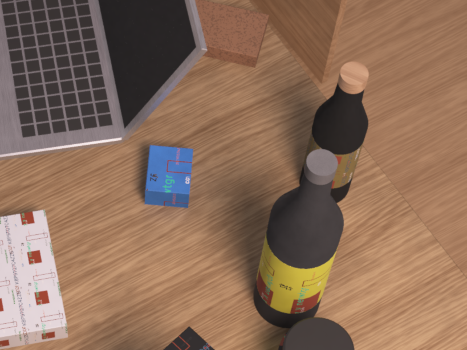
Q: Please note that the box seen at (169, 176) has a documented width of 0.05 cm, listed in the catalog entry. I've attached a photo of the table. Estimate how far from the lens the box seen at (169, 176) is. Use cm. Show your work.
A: 0.05 cm can't be right, so I'll go by the picture.
True size ≈ 5.1 cm
Edges: (147, 174), (190, 178)
Size in the image = √((190 - 147)² + (178 - 174)²) = 43 px
Focal length ≈ 1350 px
Depth = focal length × true size / size in the image = 1350 × 5.1 / 43 = 160.1 cm
